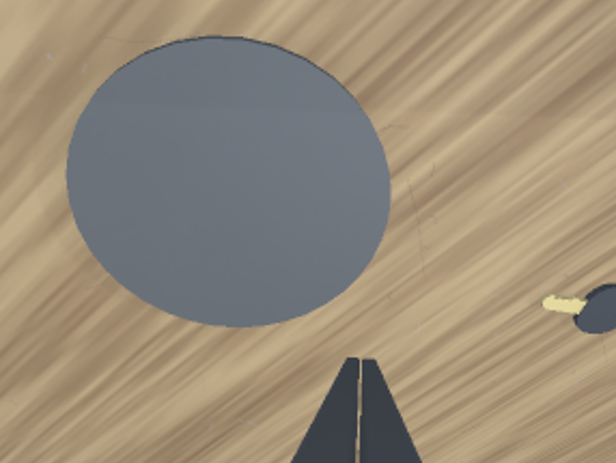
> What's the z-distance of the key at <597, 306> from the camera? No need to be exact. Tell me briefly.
Looks like 0.19m.
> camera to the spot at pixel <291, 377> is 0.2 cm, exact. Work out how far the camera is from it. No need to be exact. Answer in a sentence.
Roughly 0.2m. The 0.2 cm figure must have the wrong number or unit.
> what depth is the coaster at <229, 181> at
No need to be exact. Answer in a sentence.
It's about 0.15m away.
